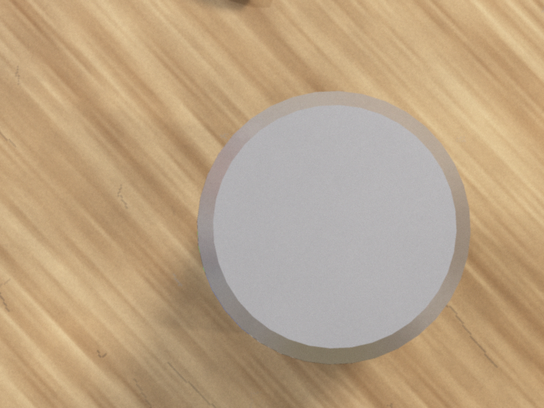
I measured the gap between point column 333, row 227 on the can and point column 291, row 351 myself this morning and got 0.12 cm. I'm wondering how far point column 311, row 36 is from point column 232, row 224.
around 14.2 cm
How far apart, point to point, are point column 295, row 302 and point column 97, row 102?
around 15.3 cm
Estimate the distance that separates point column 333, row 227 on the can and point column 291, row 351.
About 3.1 cm, going by the photo. Is 0.12 cm a typo?
